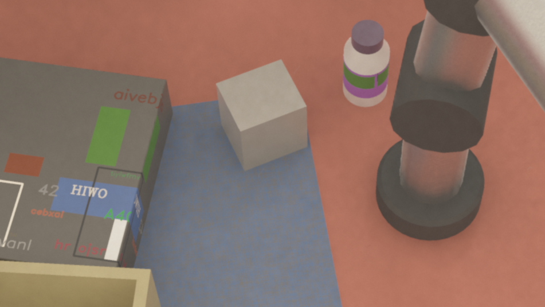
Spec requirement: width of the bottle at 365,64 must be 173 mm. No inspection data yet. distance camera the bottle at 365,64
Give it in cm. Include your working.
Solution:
True size ≈ 4.2 cm
Edge pixels: (343, 62), (388, 63)
Apparent size = √((388 - 343)² + (63 - 62)²) = 45 px
Focal length ≈ 1270 px
Distance from the camera = focal length · true size / apparent size = 1270 · 4.2 / 45 = 118.5 cm
